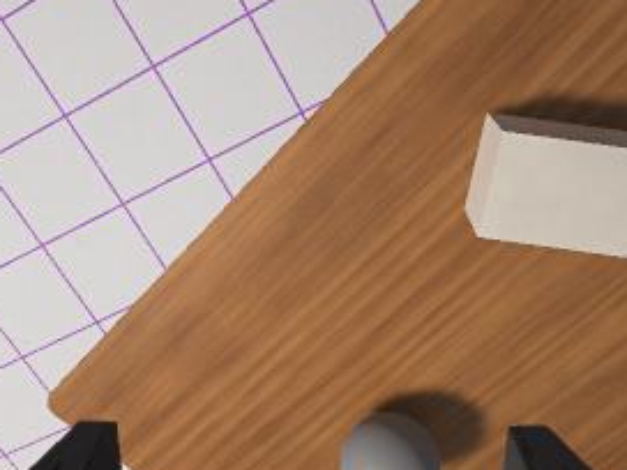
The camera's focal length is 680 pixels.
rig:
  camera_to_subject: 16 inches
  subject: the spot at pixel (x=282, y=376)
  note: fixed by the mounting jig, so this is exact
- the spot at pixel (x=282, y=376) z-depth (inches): 16
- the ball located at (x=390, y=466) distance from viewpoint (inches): 14.4
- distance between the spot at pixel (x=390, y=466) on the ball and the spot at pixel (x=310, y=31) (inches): 9
